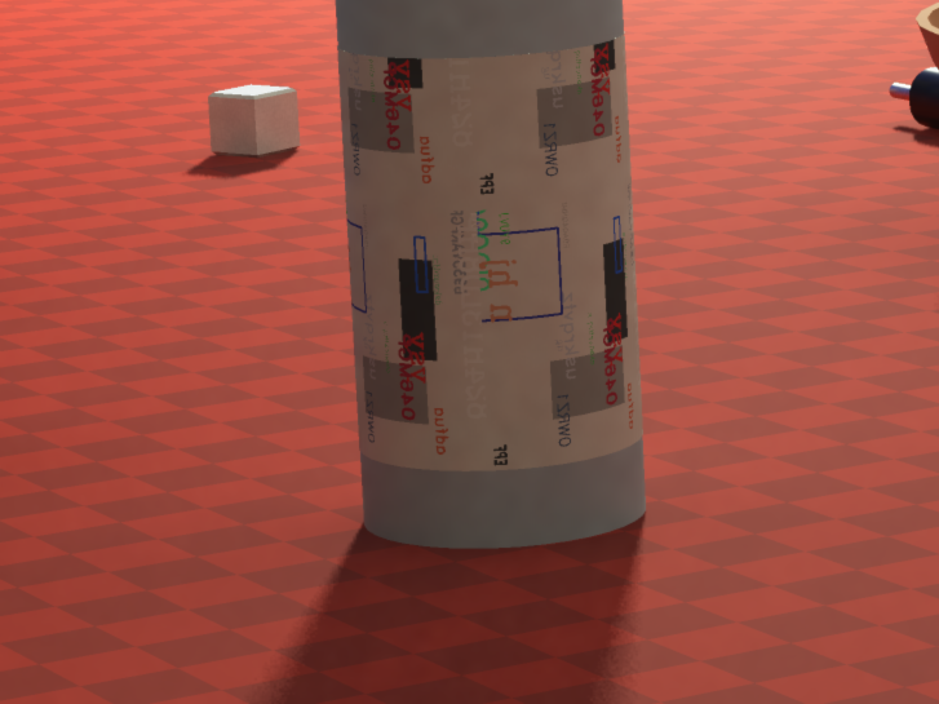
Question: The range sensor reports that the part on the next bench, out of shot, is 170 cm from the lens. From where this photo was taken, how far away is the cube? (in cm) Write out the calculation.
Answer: Real size ≈ 2.6 cm
Opposite edges: (209, 123), (297, 119)
Size in pixels = √((297 − 209)² + (123 − 119)²) = 88 px
Focal length ≈ 4720 px
Depth = focal length × real size / size in pixels = 4720 × 2.6 / 88 = 139.5 cm
